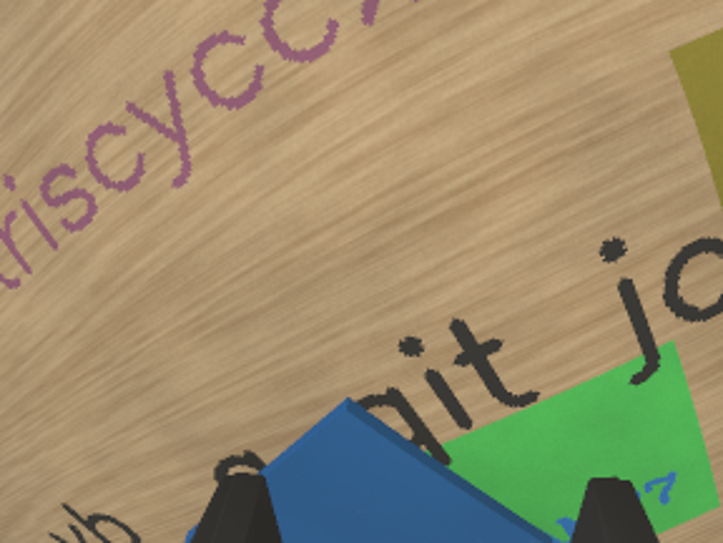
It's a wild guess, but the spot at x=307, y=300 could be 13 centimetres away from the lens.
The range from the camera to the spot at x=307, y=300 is 11 centimetres.
